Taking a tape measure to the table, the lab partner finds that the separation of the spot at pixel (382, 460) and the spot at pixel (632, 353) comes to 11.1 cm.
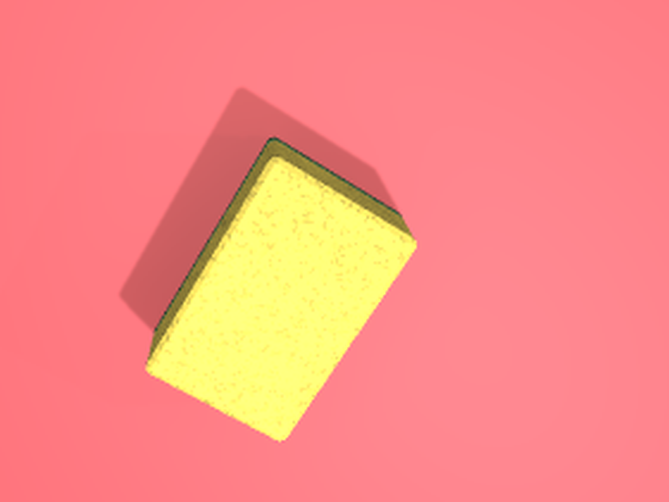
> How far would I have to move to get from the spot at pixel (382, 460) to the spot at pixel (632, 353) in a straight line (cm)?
11.1
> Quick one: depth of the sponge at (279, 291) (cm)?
34.9
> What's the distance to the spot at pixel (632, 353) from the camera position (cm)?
40.9
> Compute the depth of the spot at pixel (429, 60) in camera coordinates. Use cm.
36.8
